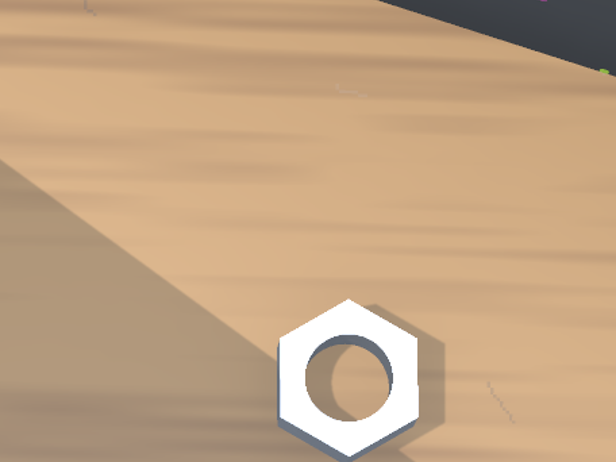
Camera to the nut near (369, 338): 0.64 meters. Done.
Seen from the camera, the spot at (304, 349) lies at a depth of 0.64 meters.
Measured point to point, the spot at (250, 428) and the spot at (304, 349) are 0.01 meters apart.
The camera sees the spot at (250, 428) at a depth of 0.64 meters.
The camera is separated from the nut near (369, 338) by 0.64 meters.
